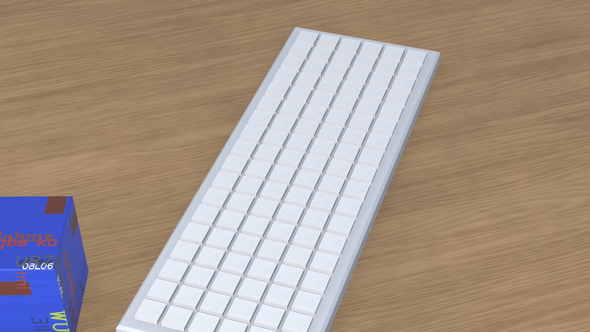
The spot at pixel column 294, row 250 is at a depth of 77.4cm.
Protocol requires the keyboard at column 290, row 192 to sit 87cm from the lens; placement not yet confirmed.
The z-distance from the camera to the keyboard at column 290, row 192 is 81.7cm.
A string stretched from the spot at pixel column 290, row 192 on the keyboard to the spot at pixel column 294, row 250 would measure 5.8cm.
